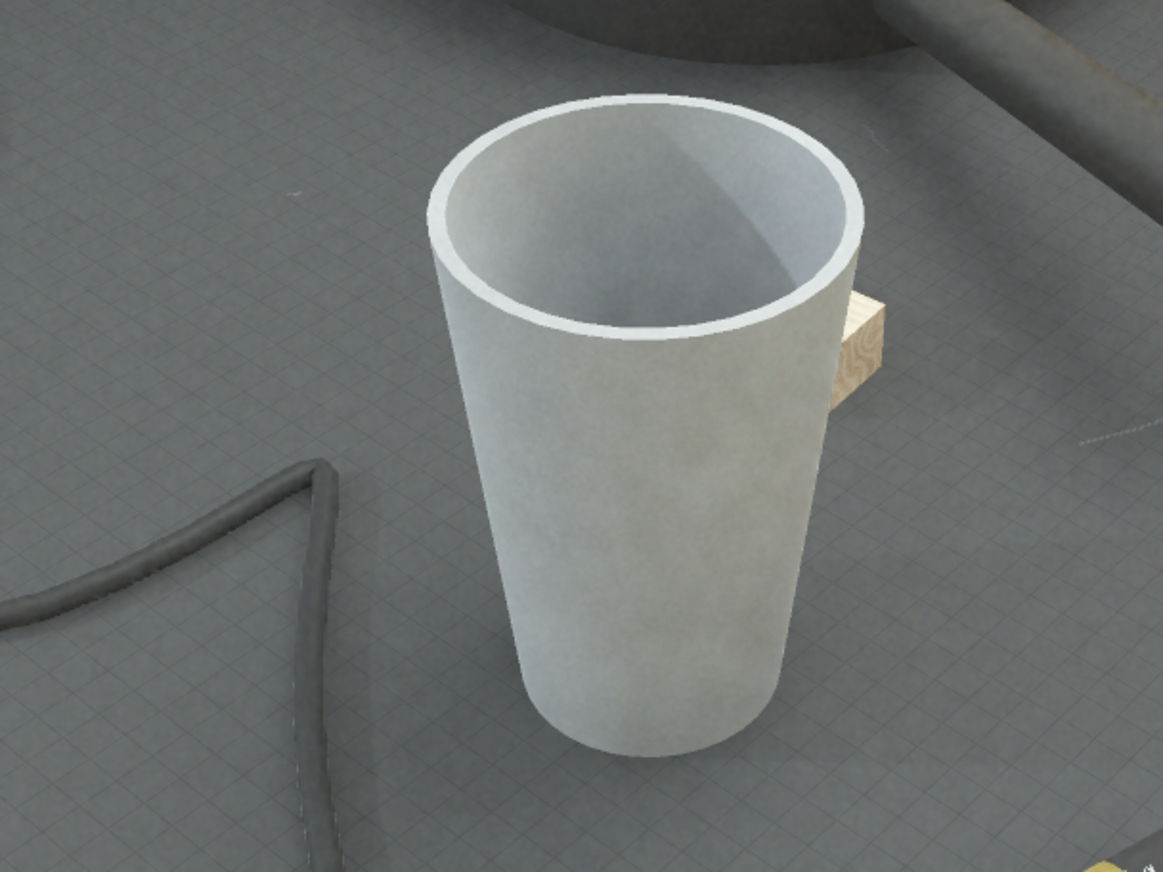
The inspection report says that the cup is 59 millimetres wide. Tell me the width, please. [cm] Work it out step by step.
Actual size = 5.9 cm (your figure)
So the width is 5.9 cm.
